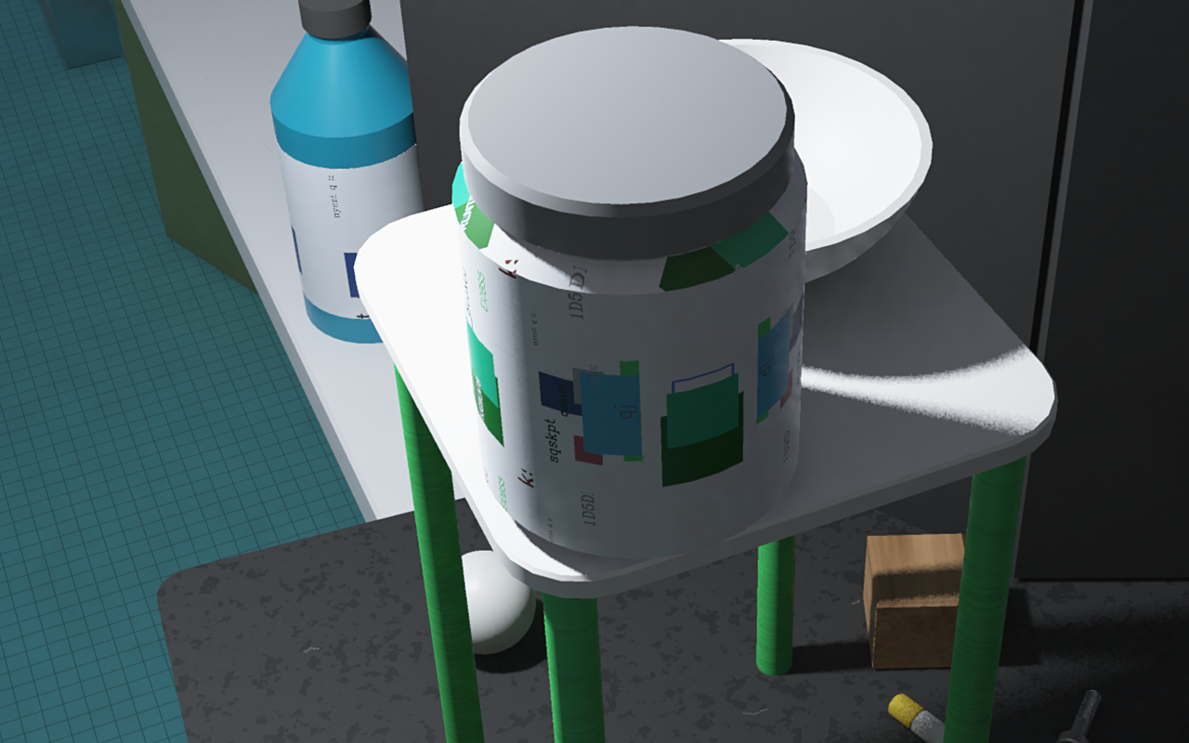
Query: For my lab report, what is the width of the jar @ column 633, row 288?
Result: 7.7 centimetres
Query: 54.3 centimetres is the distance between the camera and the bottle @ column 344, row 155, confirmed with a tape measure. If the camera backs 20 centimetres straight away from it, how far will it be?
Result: 74.3 centimetres
